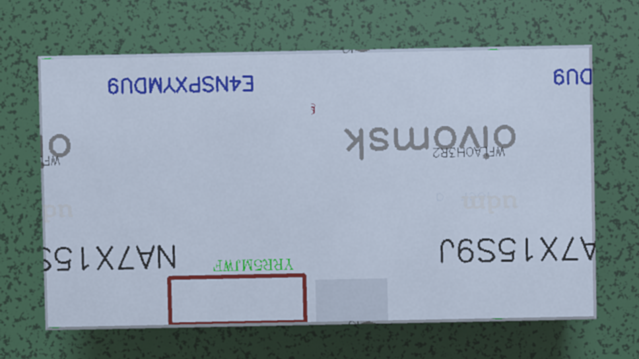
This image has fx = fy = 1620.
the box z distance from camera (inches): 15.3
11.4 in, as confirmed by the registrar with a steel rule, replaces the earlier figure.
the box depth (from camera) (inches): 11.4
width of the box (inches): 1.9
